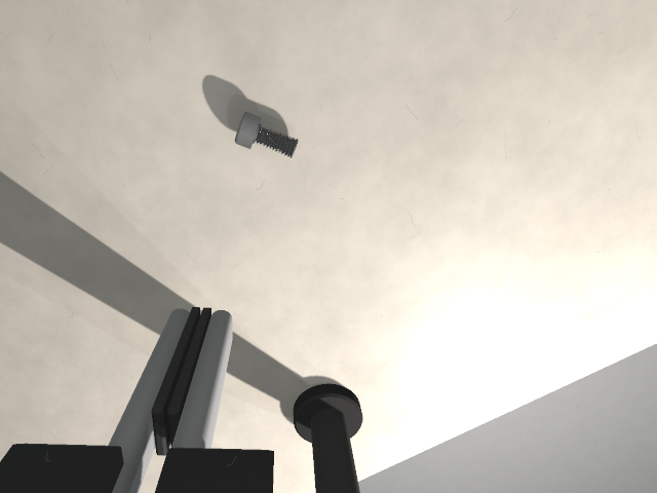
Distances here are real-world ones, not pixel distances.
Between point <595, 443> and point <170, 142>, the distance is 1.99m.
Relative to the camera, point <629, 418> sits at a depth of 1.65m.
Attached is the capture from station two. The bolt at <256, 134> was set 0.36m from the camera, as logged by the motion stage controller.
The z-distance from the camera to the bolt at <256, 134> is 0.36m.
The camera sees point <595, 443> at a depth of 1.69m.
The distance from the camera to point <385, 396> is 0.53m.
